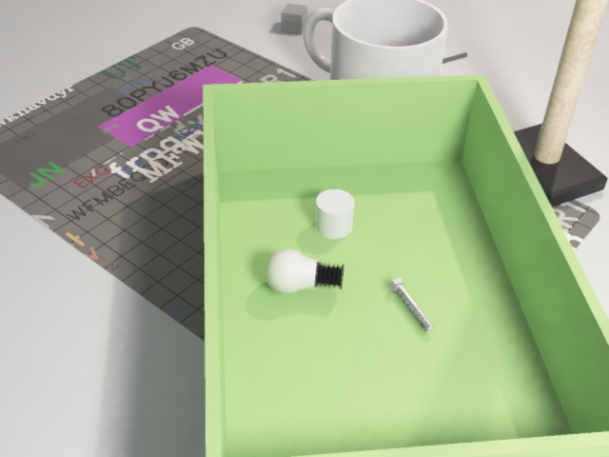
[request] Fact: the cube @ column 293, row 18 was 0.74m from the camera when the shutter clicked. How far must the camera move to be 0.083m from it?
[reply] That comes to 0.657m.
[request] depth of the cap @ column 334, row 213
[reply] The depth is 0.517m.
